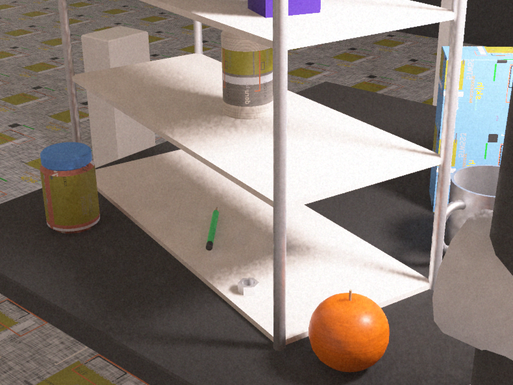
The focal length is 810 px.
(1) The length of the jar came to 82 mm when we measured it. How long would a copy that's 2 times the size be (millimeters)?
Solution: 164 mm
